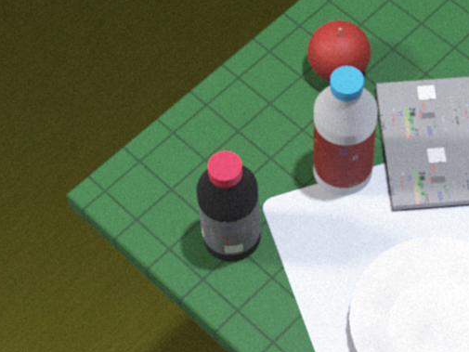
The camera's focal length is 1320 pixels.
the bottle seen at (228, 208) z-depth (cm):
118
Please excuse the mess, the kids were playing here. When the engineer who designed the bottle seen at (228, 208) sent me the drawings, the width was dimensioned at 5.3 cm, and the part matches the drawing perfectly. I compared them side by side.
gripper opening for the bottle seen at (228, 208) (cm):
5.3
